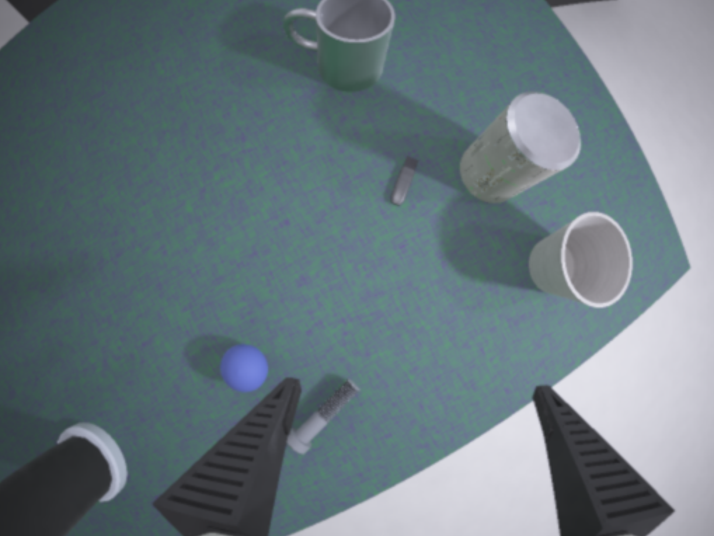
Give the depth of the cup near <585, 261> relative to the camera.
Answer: Its depth is about 345 mm.
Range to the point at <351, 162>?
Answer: 361 mm or so.
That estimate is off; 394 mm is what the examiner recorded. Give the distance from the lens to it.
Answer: 394 mm, going by the figure you gave.
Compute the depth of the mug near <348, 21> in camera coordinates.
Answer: Depth: 363 mm.
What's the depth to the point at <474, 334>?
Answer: Depth: 388 mm.
